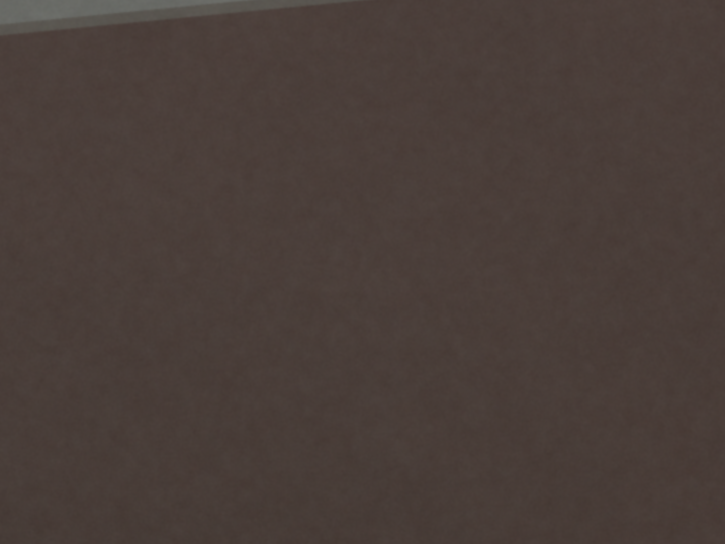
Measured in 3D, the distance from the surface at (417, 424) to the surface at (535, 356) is 23 mm.
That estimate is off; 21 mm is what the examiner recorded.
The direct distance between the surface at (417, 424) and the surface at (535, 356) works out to 21 mm.
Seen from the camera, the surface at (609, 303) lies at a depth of 278 mm.
